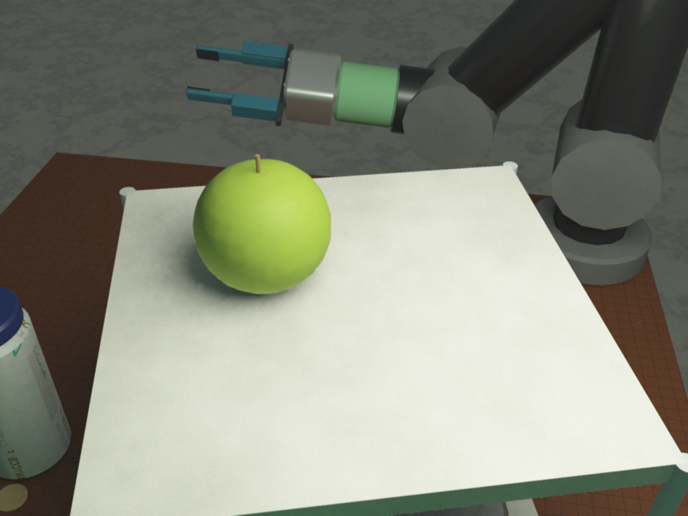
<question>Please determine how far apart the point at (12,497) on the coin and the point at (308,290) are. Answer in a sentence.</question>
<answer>They're about 31.3 cm apart.</answer>
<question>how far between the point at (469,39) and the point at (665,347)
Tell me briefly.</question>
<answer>Somewhere around 277.7 cm.</answer>
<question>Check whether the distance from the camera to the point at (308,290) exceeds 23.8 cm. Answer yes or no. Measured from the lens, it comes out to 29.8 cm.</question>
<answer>yes</answer>
